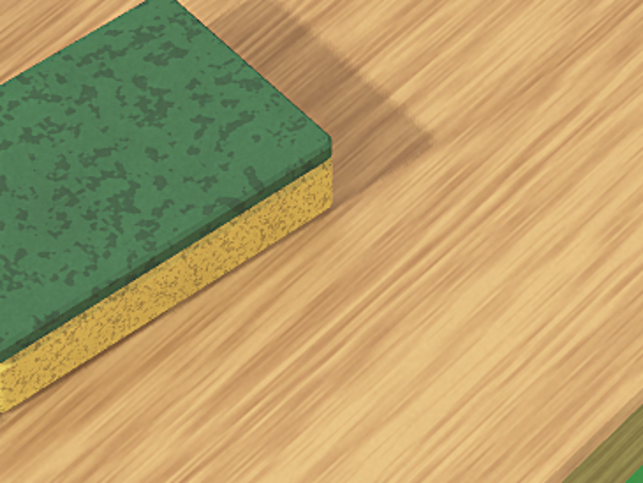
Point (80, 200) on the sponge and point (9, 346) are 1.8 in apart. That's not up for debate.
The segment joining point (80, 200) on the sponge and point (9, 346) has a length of 1.8 in.
